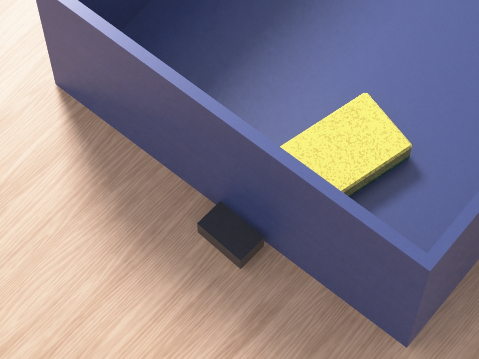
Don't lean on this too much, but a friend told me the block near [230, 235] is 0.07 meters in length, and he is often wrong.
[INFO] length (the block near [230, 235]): 0.05 meters
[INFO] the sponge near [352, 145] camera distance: 1.28 meters
